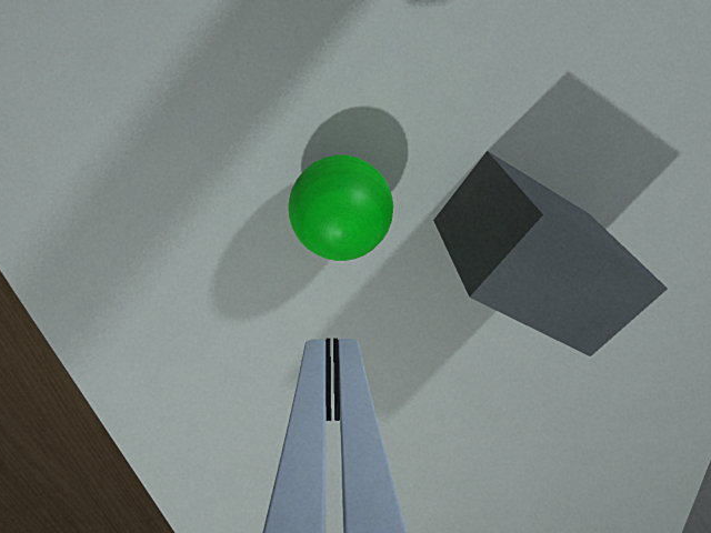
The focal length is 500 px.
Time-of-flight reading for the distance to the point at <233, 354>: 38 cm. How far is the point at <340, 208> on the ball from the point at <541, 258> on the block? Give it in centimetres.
10.3
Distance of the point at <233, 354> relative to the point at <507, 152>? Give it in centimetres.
24.2
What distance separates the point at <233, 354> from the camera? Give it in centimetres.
38
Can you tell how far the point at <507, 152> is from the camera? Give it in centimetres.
30.9
